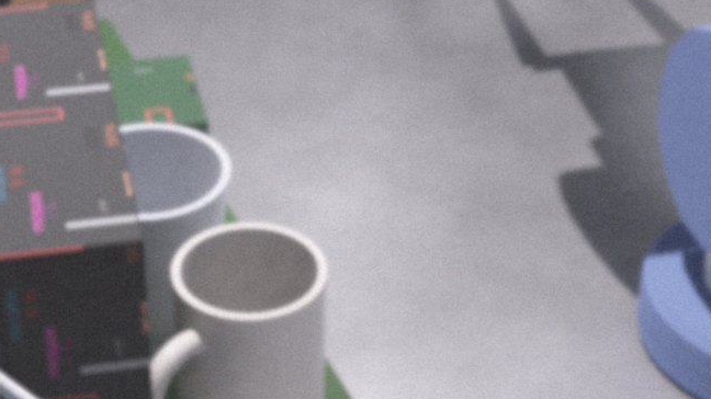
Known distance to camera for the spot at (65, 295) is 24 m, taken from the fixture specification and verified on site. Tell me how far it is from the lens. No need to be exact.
About 0.5 m, going by the photo. Is 24 m a typo?
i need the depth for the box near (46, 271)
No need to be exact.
About 0.49 m from the camera.
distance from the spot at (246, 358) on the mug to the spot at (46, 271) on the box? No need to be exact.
About 0.19 m apart.
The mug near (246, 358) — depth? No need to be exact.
It's about 0.67 m away.
